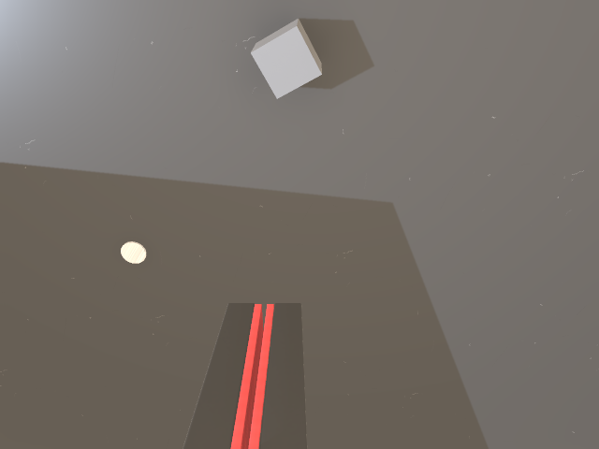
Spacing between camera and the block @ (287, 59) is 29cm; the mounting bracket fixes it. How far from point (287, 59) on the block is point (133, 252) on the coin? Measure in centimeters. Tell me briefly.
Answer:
20.3 cm
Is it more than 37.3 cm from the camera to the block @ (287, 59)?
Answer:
Nope.
